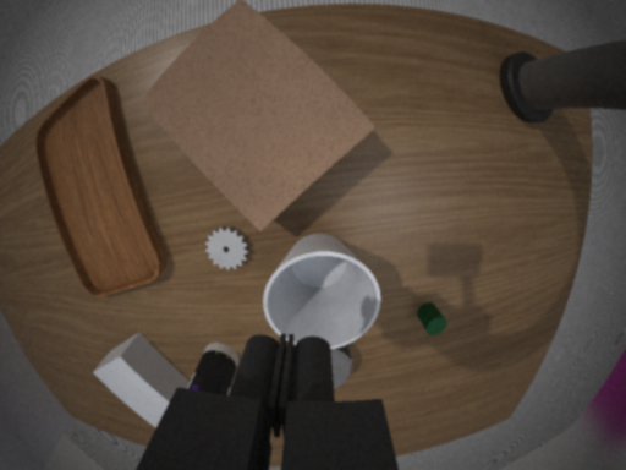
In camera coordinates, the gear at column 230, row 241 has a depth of 26 centimeters.
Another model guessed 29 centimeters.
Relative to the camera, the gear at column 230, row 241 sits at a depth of 26 centimeters.
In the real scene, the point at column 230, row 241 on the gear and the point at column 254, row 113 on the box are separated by 13 centimeters, point to point.
